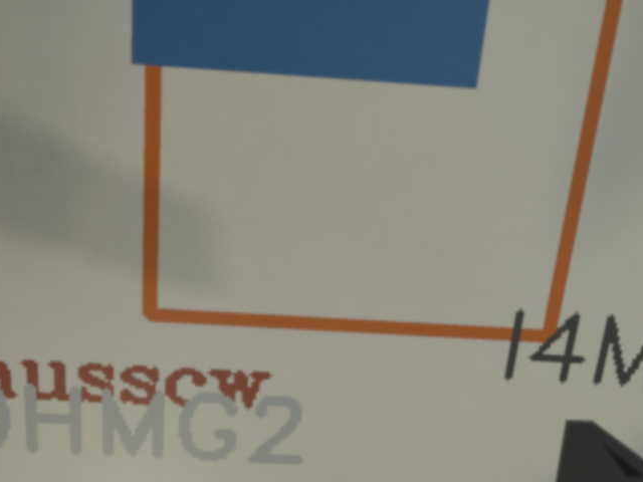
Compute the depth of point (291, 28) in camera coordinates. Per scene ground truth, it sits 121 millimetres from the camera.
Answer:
It's 121 millimetres away.
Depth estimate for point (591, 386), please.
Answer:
It's 146 millimetres away.
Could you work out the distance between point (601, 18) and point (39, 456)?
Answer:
It comes to 130 millimetres.
